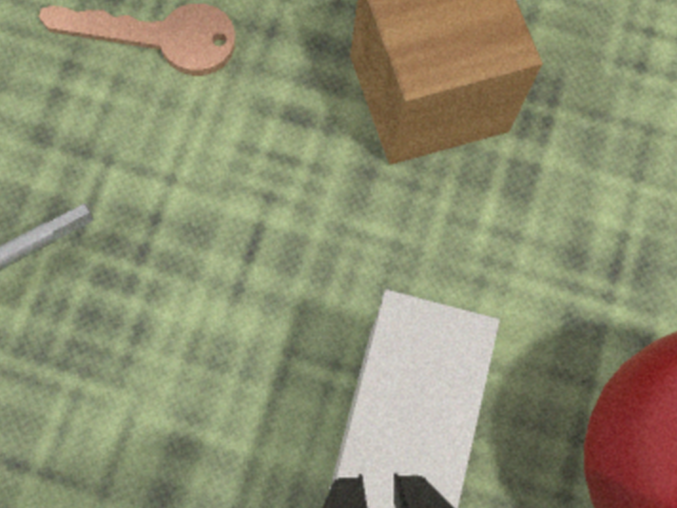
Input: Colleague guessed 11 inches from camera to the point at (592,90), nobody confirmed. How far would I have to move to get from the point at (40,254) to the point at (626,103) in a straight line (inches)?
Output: 6.1 inches
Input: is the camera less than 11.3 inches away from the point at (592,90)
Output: Yes.
